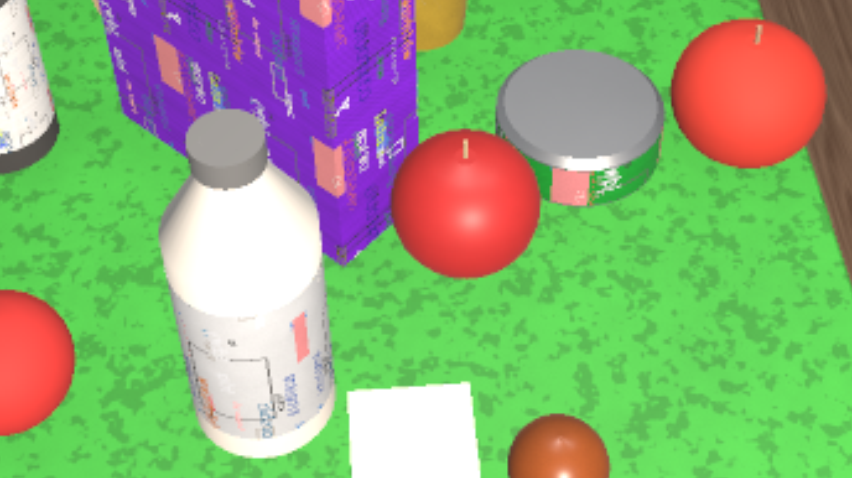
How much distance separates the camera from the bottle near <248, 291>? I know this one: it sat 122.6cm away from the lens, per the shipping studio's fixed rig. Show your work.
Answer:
Depth: about 122.6 cm (given)
Answer: 122.6 cm
